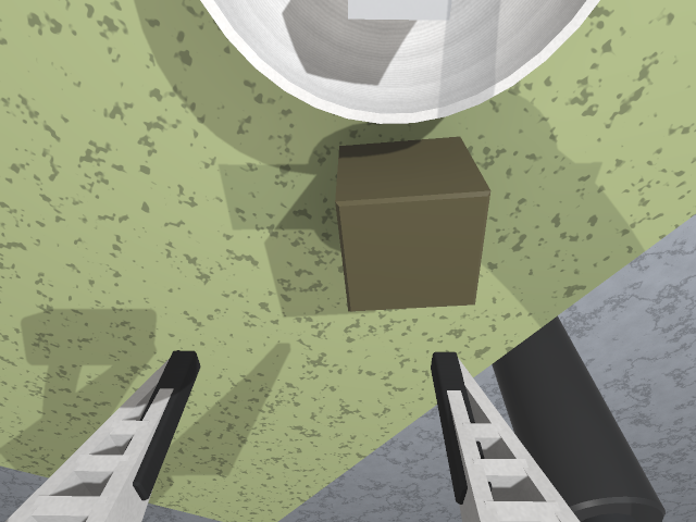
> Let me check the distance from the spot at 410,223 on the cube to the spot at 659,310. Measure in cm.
About 160 centimeters apart.
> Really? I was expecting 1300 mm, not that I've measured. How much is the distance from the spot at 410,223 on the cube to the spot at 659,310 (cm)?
About 160 centimeters apart.
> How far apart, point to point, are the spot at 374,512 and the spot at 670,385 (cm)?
My estimate is 163.7 centimeters.
